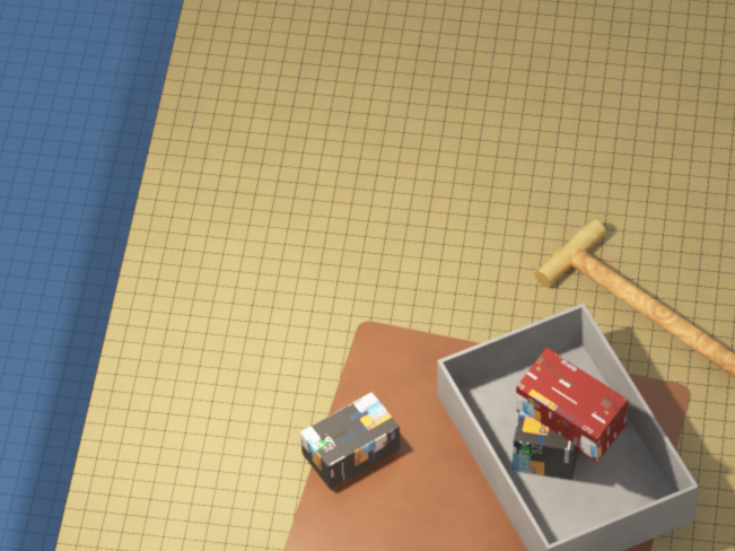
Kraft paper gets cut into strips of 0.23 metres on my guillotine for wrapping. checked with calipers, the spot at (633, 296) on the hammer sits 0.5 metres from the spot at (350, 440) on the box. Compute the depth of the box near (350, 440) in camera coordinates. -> 4.8 metres.
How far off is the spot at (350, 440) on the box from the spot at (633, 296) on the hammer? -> 0.5 metres.
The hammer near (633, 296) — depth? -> 4.98 metres.
